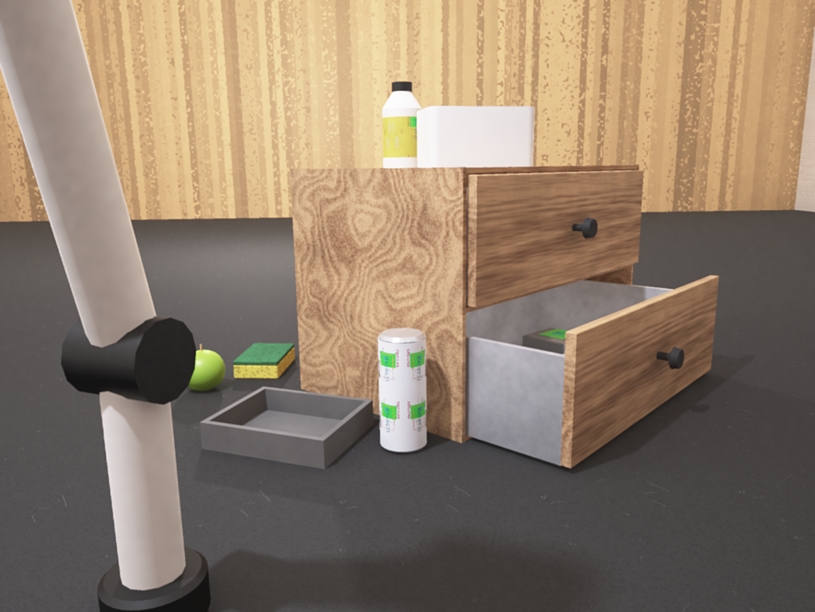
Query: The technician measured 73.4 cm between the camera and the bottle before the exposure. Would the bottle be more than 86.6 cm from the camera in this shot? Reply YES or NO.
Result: NO.
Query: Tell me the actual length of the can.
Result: 11 cm.
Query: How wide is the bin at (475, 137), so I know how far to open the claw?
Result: 5.9 cm.
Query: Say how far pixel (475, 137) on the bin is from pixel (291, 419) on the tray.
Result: 33.6 cm.
